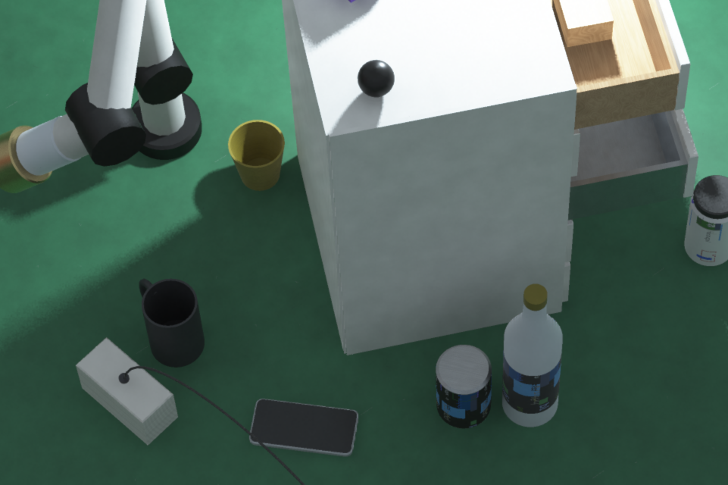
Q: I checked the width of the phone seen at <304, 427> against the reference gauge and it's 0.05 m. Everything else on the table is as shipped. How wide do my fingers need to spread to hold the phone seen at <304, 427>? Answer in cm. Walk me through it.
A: Actual span: about 5.0 cm (your figure)
There's nothing to calculate: the width is 5.0 cm.
